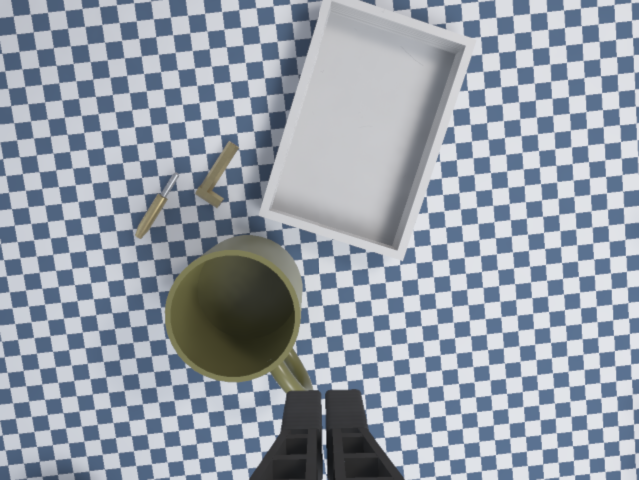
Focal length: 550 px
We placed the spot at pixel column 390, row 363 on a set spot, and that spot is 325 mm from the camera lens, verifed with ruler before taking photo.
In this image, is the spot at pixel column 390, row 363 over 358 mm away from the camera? No.
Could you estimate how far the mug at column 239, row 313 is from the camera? 316 mm.
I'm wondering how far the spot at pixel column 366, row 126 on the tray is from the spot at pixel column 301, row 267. 88 mm.
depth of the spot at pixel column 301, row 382 292 mm.
